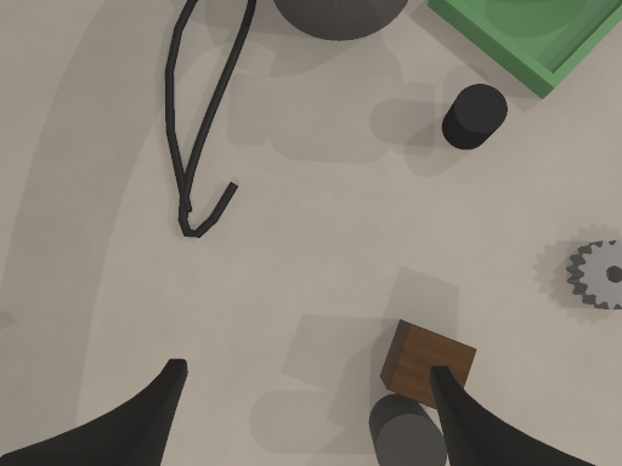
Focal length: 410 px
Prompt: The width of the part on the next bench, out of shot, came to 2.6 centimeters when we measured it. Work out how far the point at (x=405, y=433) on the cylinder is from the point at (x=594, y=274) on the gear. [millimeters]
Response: about 151 mm

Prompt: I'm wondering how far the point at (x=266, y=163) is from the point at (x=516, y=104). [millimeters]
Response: about 177 mm

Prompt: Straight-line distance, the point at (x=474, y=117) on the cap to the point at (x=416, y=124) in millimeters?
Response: about 43 mm

